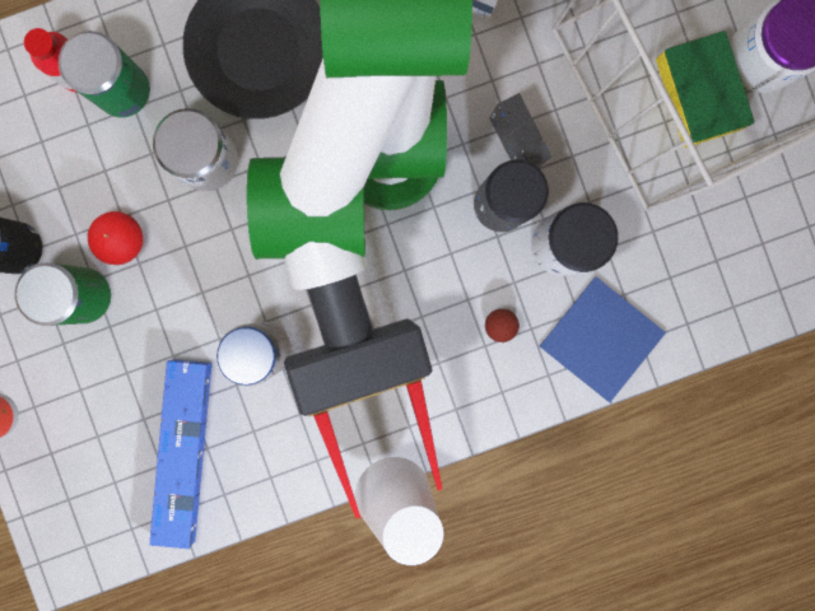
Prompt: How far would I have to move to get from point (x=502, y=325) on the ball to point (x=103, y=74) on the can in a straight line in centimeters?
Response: 50.6 cm

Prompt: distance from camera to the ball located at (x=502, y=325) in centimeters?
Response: 98.3 cm

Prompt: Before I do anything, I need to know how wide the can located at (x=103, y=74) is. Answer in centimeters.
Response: 6.2 cm

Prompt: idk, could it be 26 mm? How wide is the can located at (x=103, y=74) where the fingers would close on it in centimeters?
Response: 6.2 cm

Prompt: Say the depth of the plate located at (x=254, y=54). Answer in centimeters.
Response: 101.9 cm

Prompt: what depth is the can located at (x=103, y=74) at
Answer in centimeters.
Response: 90.1 cm

